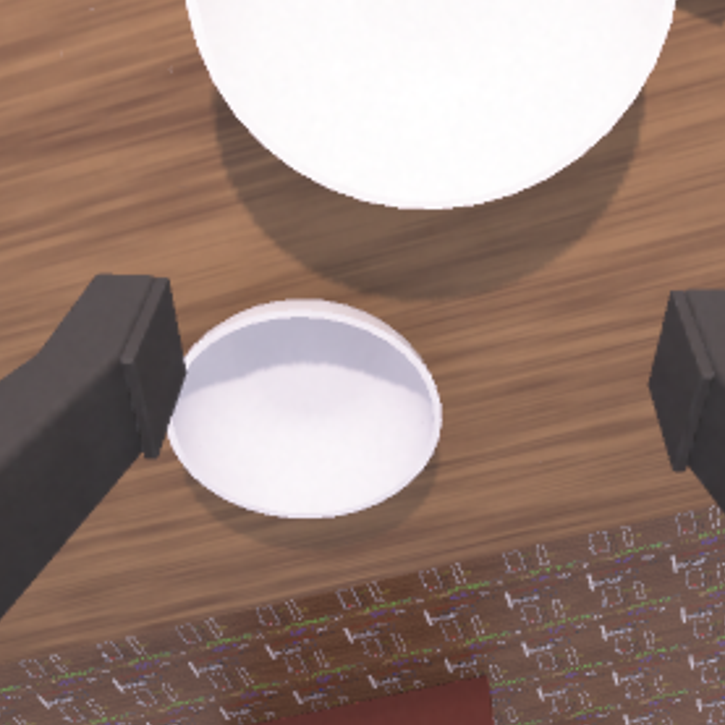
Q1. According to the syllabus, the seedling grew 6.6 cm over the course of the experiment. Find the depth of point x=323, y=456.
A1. 38.8 cm

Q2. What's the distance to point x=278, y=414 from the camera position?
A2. 38.3 cm

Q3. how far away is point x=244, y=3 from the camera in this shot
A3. 25 cm

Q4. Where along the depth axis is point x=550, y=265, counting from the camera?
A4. 33.8 cm

